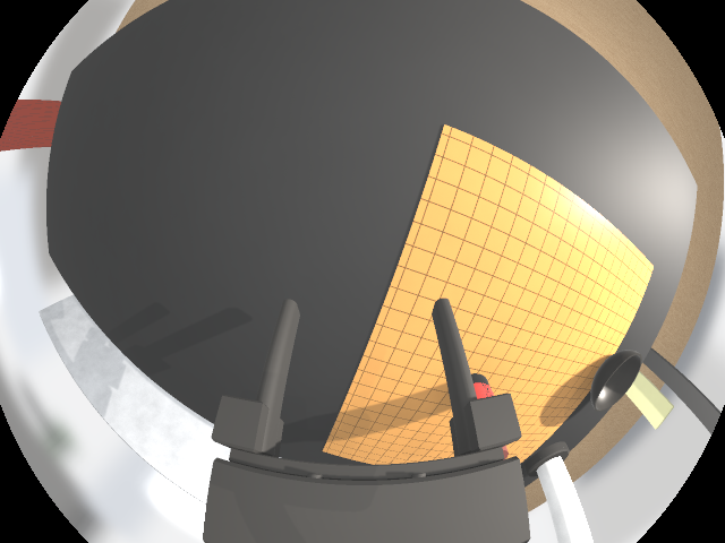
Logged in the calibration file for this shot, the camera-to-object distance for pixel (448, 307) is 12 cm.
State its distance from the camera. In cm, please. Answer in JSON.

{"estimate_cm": 12}

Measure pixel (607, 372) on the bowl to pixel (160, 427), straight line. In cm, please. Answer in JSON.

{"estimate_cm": 91.9}

